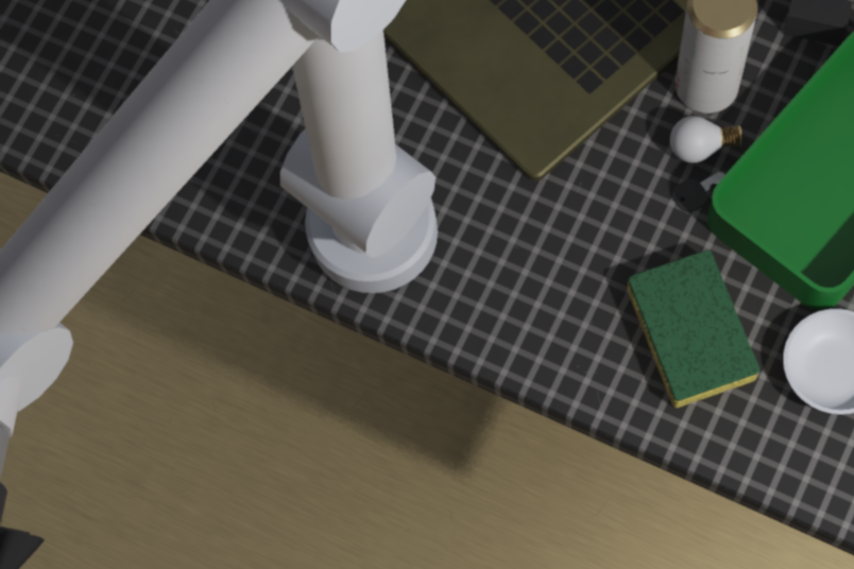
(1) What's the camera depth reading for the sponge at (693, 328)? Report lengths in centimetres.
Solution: Relative to the camera, the sponge at (693, 328) sits at a depth of 121.1cm.
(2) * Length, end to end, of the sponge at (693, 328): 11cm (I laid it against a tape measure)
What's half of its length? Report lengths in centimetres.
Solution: It works out to 5.5cm.
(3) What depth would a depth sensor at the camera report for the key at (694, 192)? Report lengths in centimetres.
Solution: The key at (694, 192) sits 123.7cm from the camera.
